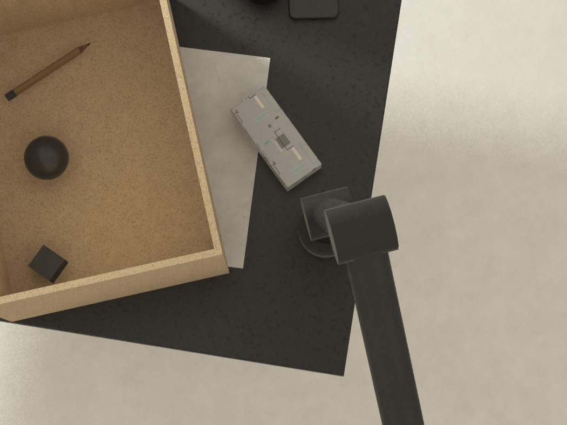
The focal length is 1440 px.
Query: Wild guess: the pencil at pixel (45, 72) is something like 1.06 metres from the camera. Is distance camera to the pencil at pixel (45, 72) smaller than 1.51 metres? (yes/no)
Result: no
